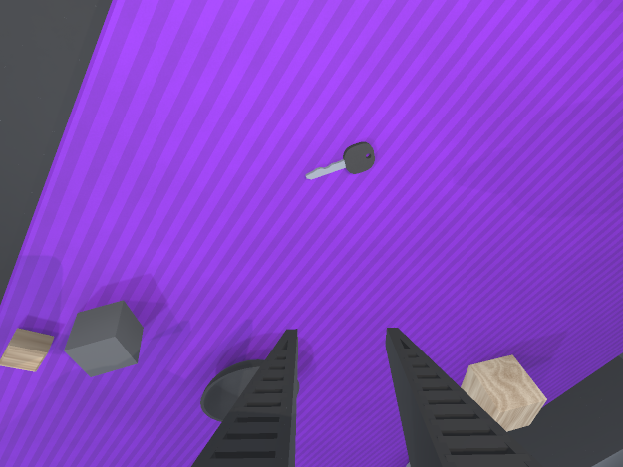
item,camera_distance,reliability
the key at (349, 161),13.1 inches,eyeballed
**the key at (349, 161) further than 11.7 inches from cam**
no

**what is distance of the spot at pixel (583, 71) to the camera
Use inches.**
10.1 inches

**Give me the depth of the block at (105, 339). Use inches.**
10 inches

